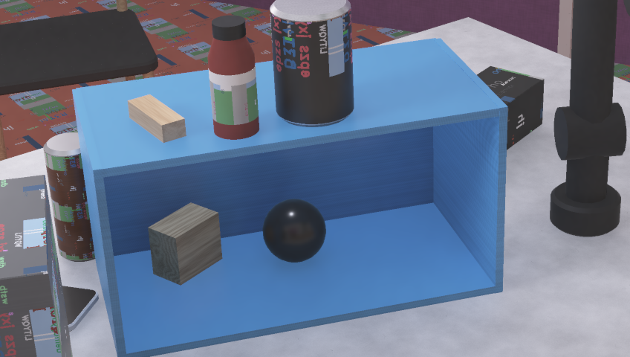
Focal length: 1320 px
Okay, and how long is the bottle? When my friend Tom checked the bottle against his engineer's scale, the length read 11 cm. 11 cm
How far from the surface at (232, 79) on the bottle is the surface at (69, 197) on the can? 29.2 cm
